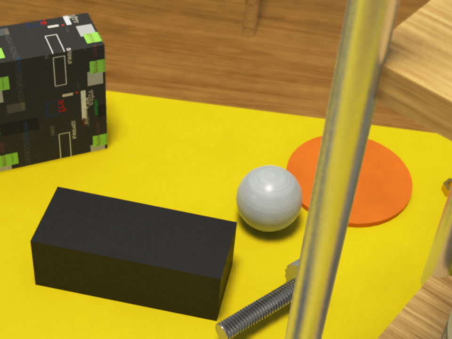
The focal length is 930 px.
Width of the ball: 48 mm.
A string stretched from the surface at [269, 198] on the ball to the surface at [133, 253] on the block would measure 109 mm.
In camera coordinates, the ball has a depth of 665 mm.
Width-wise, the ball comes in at 48 mm.
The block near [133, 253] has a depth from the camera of 609 mm.
